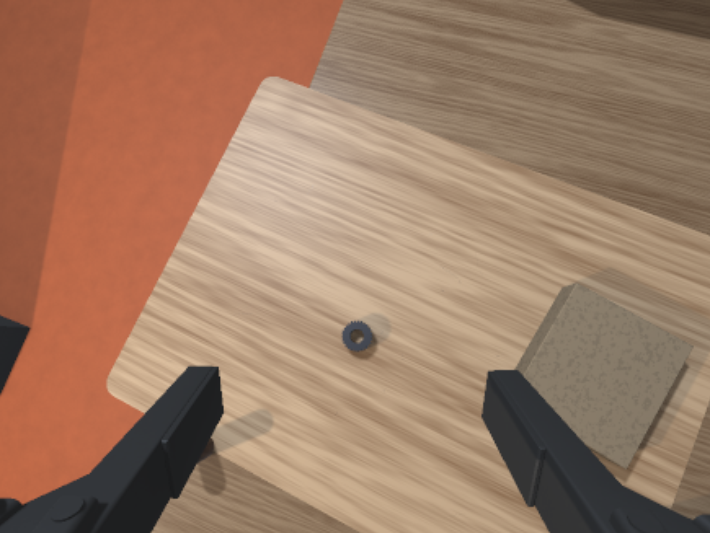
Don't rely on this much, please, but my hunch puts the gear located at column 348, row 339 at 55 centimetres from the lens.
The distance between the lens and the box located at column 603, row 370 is 33 centimetres.
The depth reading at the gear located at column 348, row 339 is 37 centimetres.
